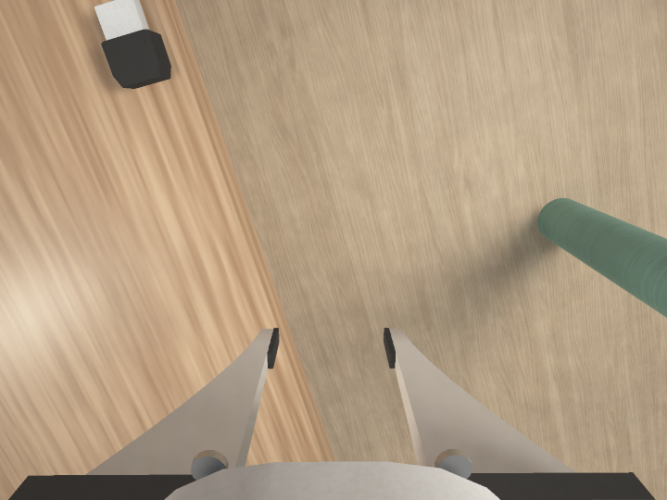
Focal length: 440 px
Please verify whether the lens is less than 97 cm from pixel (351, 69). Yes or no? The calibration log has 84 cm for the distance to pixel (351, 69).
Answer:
Yes.
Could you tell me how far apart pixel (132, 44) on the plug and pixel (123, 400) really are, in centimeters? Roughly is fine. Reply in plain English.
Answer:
I get 22 cm.
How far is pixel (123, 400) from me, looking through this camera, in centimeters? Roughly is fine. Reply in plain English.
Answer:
The camera is 30 cm from pixel (123, 400).
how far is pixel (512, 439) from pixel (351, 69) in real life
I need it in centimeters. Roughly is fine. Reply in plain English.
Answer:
Straight line: 84 cm.
